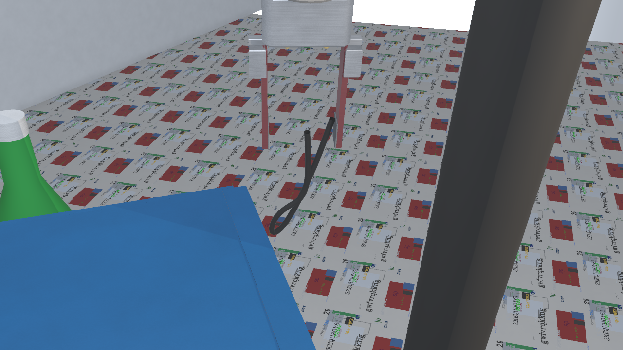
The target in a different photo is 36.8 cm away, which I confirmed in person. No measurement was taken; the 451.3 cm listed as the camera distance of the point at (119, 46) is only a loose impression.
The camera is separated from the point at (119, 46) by 400.3 cm.
